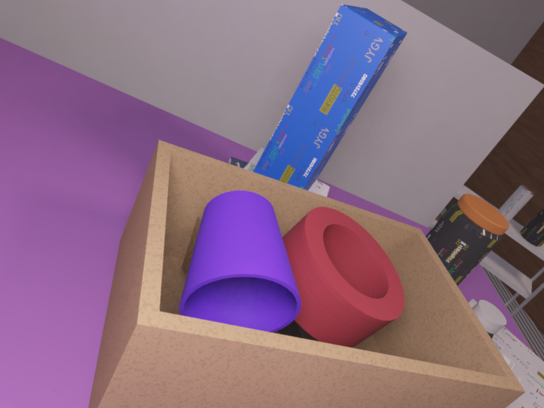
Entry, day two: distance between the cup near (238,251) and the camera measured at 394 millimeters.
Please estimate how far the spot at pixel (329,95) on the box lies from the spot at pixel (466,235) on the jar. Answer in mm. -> 390 millimeters.
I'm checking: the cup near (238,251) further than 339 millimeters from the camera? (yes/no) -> Yes.
